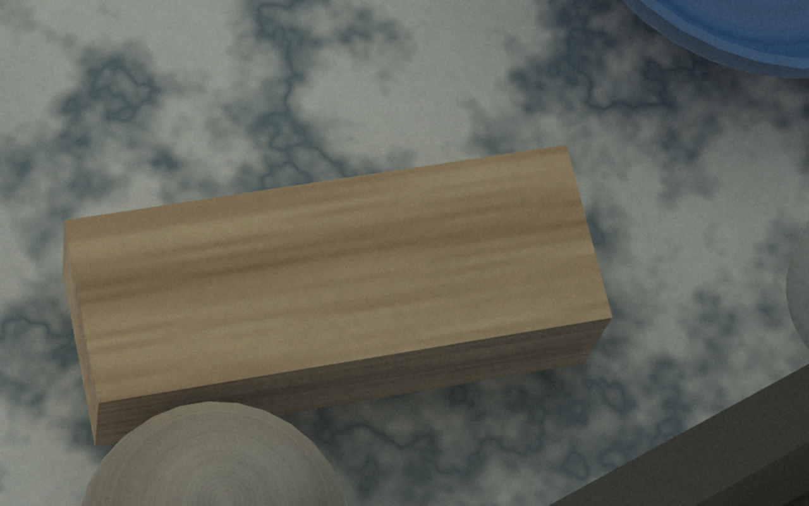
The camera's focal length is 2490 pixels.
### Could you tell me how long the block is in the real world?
5.3 in

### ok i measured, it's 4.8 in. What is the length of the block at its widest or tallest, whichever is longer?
4.8 in

